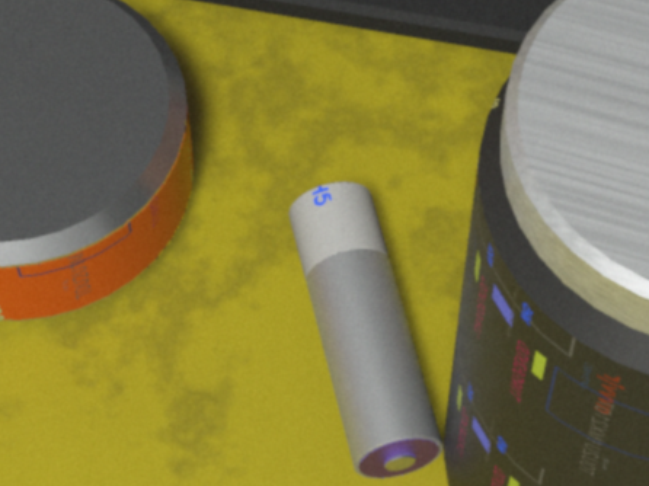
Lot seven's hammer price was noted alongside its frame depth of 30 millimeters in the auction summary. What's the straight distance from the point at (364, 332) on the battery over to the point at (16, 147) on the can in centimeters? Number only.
9.3

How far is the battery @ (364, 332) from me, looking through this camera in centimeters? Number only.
44.2

